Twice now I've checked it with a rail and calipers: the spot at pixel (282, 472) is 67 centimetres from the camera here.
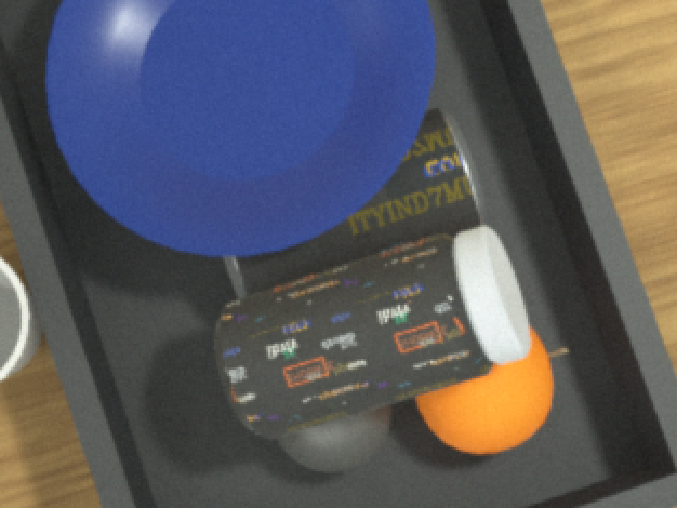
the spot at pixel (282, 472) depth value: 67 centimetres.
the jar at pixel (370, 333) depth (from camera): 56.8 centimetres.
